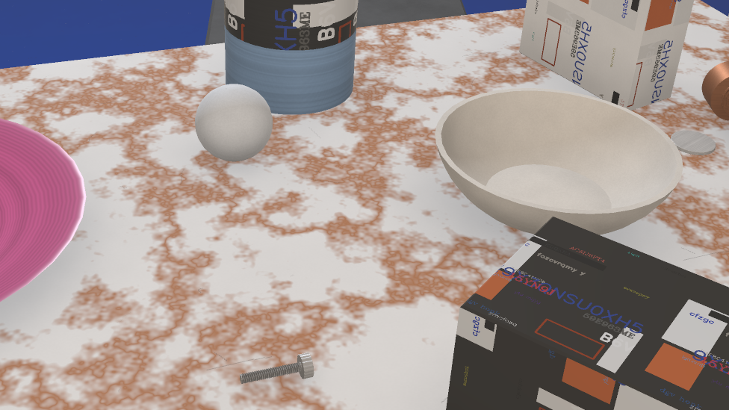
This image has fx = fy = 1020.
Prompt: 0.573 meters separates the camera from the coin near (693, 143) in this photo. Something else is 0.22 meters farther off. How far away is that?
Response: 0.793 meters

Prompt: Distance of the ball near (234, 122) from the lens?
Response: 0.507 meters

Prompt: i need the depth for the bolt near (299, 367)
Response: 0.399 meters

